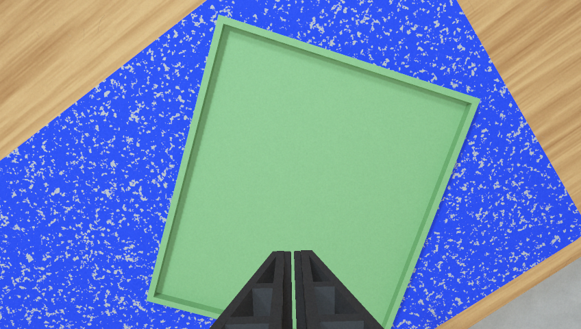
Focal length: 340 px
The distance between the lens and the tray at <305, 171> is 35.2 cm.
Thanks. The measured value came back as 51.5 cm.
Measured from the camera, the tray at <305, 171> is 51.5 cm away.
